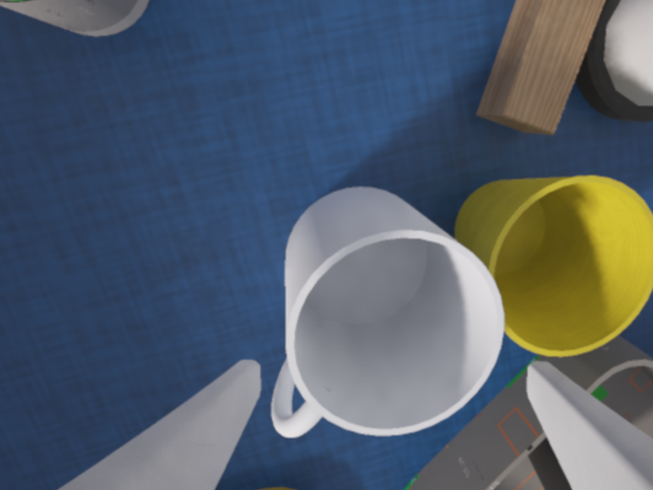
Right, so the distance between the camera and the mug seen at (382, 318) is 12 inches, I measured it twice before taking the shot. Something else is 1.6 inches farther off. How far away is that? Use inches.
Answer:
Going by the figure you gave, it's 13.6 inches.
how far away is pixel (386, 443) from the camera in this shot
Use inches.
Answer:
The depth is 13.2 inches.
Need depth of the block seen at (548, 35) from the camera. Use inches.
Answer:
Depth: 9.2 inches.
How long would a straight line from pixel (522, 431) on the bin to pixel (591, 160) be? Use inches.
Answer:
I get 7.1 inches.
